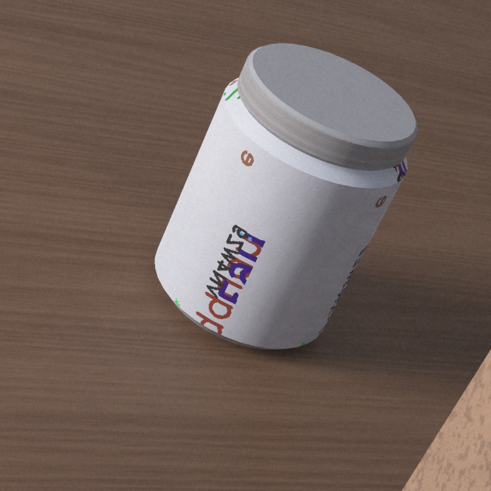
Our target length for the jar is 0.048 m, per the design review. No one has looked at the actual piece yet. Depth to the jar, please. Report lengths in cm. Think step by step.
Real span ≈ 13.7 cm
Opposite edges: (214, 334), (350, 61)
Span in pixels = √((350 - 214)² + (334 - 61)²) = 305 px
Focal length ≈ 1270 px
Distance from the camera = focal length × real span / span in pixels = 1270 × 13.7 / 305 = 57.0 cm
